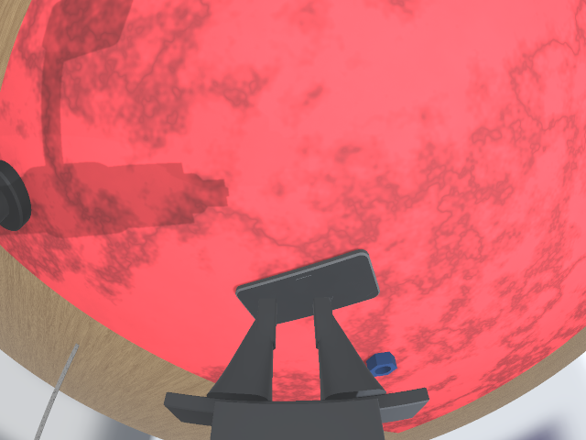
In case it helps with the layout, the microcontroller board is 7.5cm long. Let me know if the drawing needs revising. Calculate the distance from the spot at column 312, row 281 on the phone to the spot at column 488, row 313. ~27.9cm
